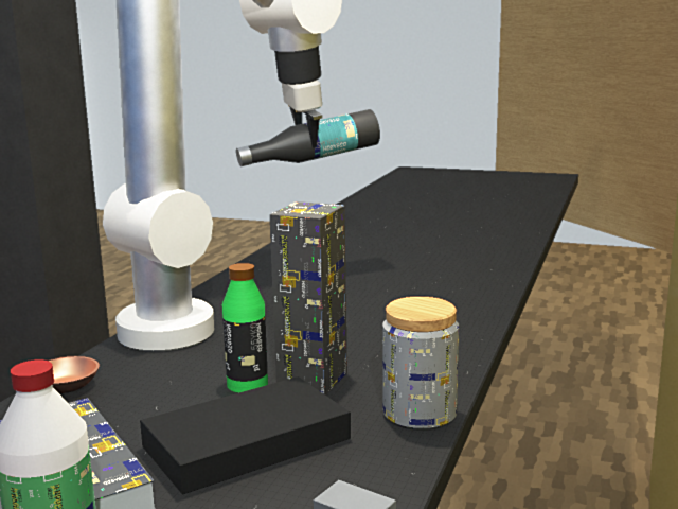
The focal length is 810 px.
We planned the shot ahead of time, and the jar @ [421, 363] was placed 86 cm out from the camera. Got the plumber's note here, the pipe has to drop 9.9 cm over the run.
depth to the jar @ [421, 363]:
86 cm
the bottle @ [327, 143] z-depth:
129.8 cm
